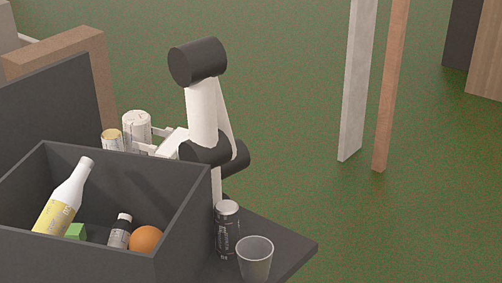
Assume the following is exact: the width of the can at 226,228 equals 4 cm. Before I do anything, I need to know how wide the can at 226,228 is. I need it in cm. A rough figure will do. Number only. 4
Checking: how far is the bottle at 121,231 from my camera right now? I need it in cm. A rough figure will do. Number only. 103
